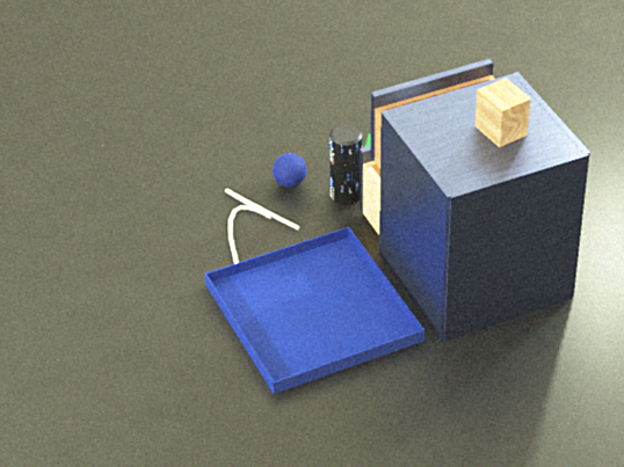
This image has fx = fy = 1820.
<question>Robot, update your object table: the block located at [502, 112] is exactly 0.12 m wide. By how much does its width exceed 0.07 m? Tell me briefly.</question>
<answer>That would be 0.05 m.</answer>
